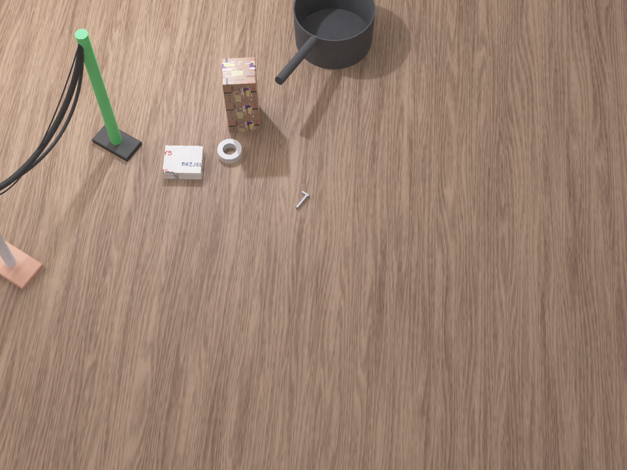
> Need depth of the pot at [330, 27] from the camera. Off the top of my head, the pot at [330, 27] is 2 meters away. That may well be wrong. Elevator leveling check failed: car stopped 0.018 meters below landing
around 2.52 meters
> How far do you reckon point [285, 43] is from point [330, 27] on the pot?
around 0.13 meters
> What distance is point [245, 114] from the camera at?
around 2.32 meters
